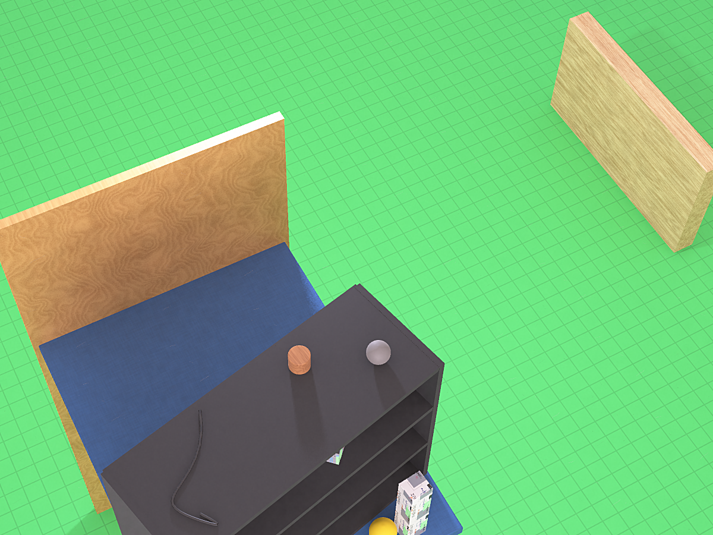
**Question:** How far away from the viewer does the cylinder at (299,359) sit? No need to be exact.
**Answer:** Roughly 2 m

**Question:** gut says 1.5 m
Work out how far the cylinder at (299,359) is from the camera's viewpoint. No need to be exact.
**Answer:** Roughly 2 m

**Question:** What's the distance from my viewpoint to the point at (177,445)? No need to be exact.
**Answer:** Roughly 1.9 m

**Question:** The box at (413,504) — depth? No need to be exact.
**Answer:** Roughly 2.1 m

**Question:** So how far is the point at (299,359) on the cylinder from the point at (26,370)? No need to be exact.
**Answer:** Roughly 1.7 m

